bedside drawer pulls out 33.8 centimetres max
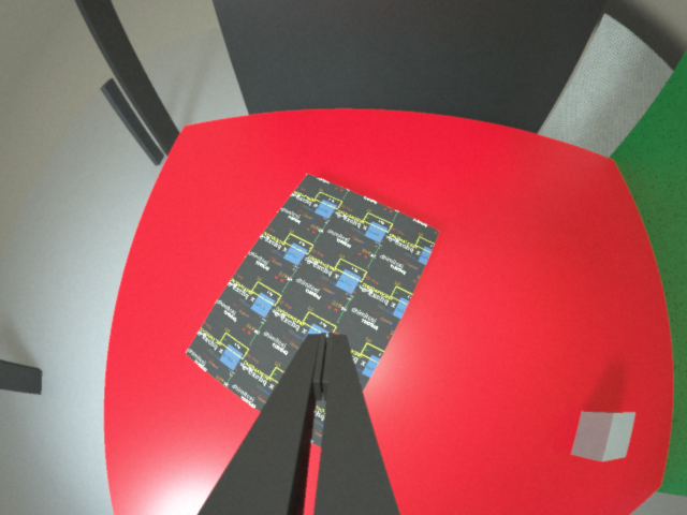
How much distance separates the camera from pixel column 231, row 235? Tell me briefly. Somewhere near 25.1 centimetres.
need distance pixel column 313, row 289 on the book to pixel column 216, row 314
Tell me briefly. About 8.6 centimetres.
